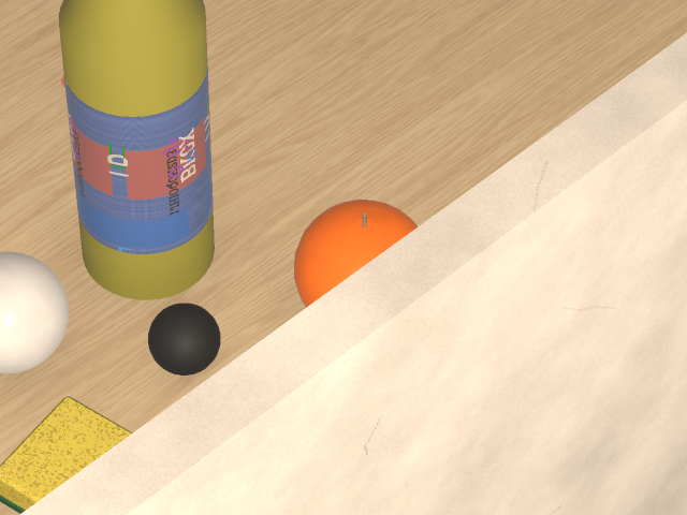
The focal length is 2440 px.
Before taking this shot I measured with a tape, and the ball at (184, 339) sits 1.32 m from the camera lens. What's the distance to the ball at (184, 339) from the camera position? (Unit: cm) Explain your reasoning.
Distance = 132.0 cm (your figure)
So the depth is 132.0 cm.
